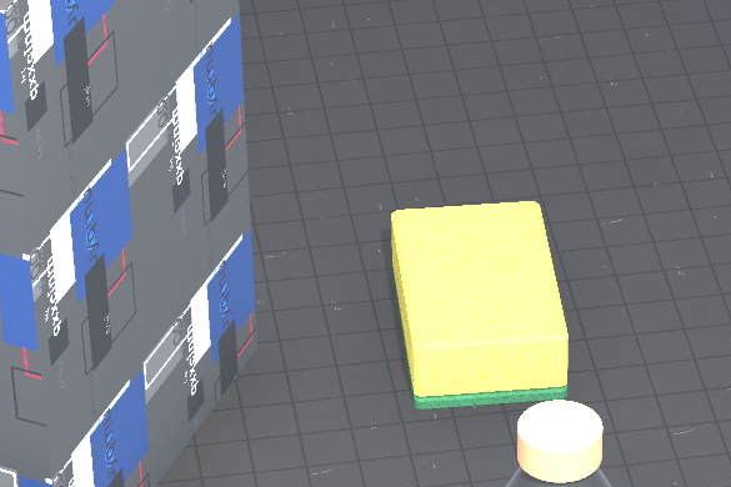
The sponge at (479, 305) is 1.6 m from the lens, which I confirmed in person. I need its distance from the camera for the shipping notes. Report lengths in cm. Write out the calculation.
Distance = 160.0 cm (given)
No estimate is needed, so the answer is 160.0 cm.
